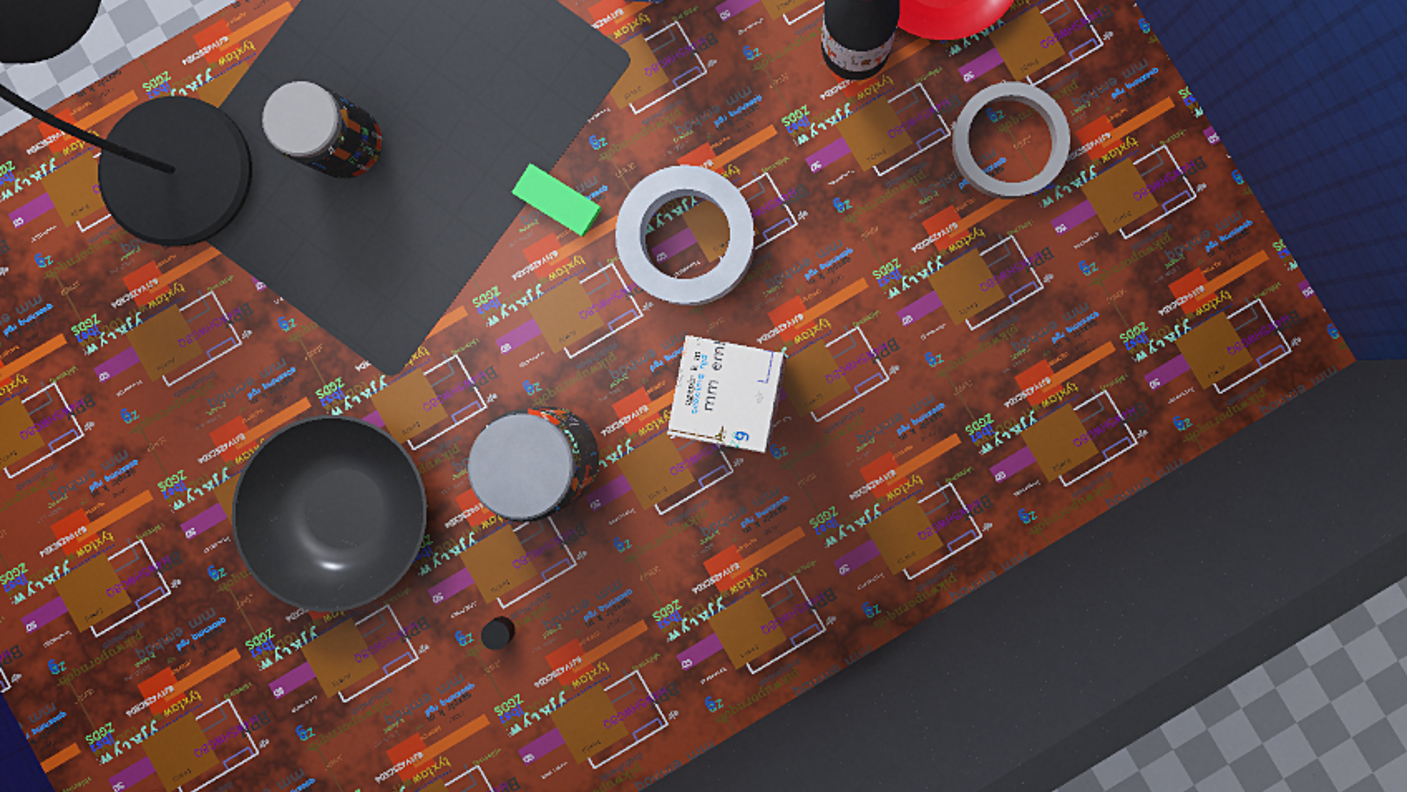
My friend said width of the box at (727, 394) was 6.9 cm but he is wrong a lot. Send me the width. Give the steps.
Depth ≈ 103.8 cm
Opposite edges: (678, 385), (777, 403)
Apparent size = √((777 - 678)² + (403 - 385)²) = 101 px
Focal length ≈ 1460 px
Real size = depth · apparent size / focal length = 103.8 · 101 / 1460 = 7.2 cm
